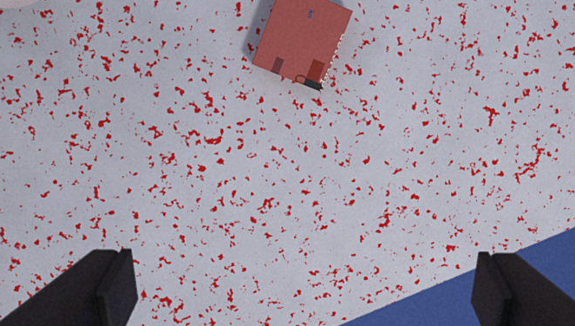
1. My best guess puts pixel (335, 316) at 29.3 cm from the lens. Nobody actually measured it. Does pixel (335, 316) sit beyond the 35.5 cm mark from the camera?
Yes.
